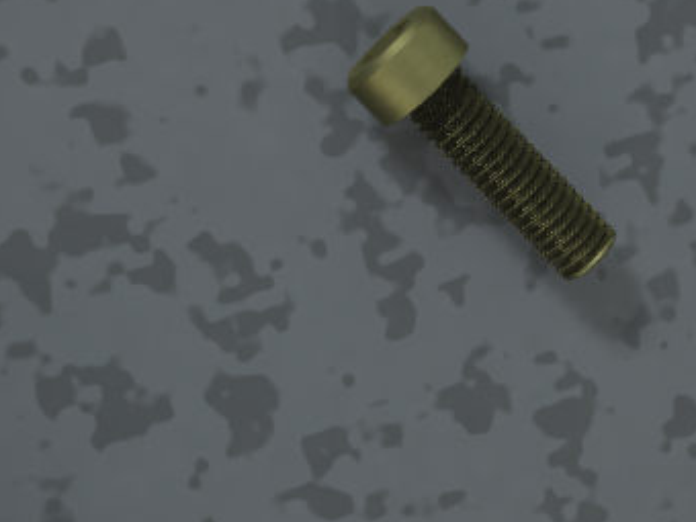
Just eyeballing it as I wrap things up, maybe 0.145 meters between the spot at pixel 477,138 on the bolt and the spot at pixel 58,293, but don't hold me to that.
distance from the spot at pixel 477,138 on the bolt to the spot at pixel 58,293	0.071 meters
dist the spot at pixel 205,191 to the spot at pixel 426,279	0.039 meters
